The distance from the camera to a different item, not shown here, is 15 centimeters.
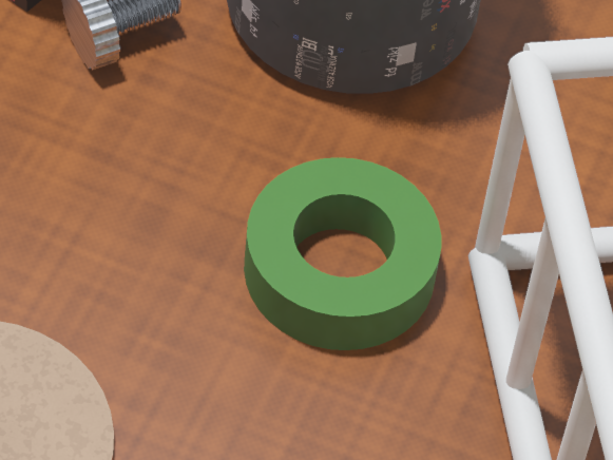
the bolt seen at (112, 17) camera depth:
84 centimeters
